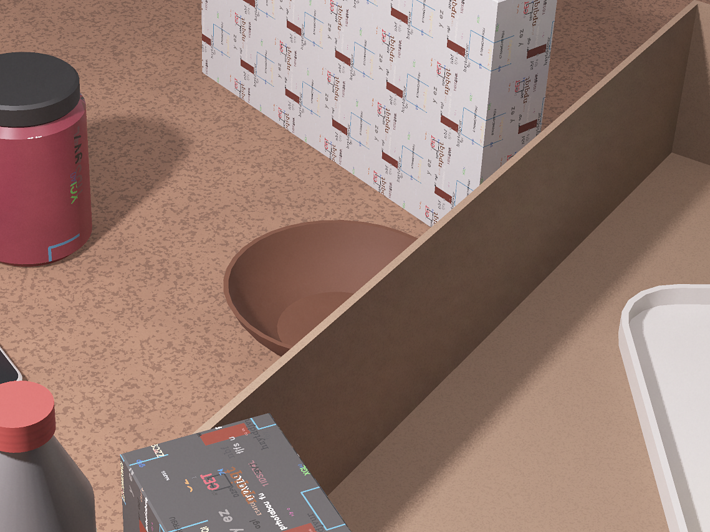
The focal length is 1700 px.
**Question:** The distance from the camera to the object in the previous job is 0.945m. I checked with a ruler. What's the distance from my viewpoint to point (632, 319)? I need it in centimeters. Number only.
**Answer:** 104.4

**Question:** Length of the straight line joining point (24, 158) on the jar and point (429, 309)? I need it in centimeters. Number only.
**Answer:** 26.8

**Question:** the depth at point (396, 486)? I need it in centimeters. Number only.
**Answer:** 91.5

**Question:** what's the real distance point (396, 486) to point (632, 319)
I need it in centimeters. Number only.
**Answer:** 21.4

